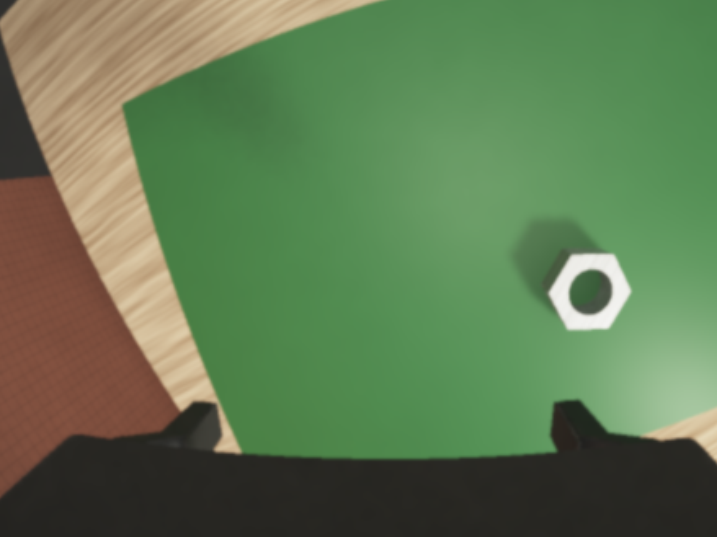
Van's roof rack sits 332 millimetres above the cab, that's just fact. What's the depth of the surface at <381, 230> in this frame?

257 millimetres

